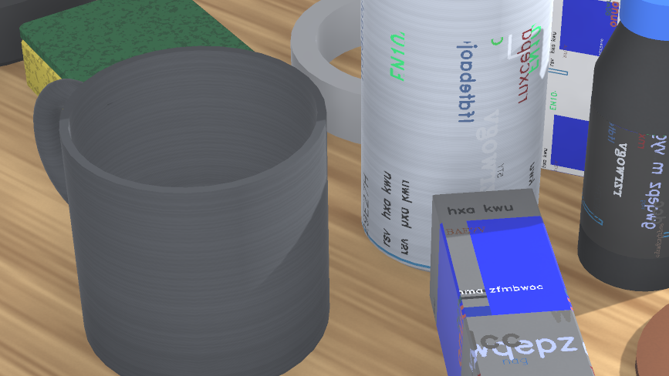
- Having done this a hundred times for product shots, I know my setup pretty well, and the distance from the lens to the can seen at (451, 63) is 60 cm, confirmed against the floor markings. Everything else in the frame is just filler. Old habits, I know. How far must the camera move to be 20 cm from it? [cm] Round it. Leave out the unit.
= 40
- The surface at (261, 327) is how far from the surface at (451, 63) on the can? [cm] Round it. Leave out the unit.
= 12
